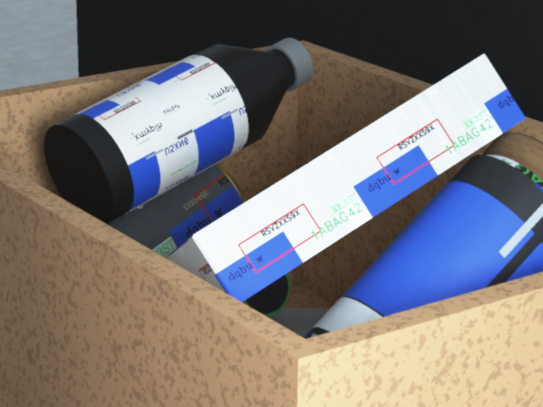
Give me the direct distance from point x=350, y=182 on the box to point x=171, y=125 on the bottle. Approximately 19.4 cm.
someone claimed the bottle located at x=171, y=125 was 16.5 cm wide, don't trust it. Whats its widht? Approximately 6.2 cm.
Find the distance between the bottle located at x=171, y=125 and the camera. Approximately 90.4 cm.
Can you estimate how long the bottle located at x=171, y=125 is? Approximately 17.5 cm.
